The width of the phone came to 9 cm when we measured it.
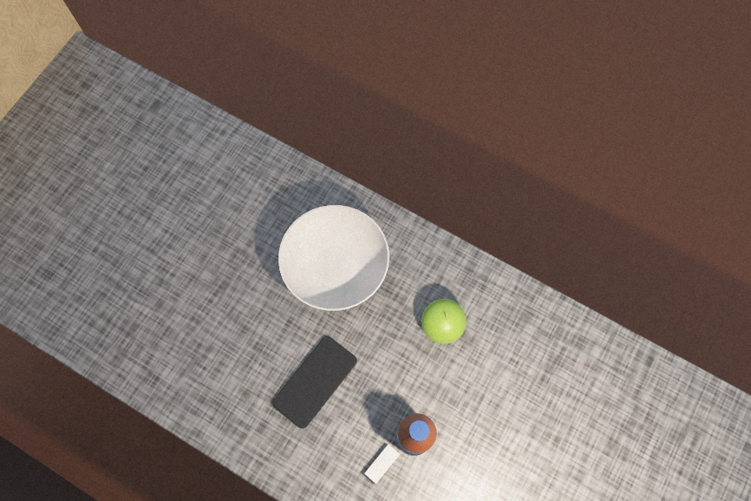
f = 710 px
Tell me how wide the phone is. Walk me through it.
Real size: about 9.0 cm (your figure)
There's nothing to calculate: the width is 9.0 cm.
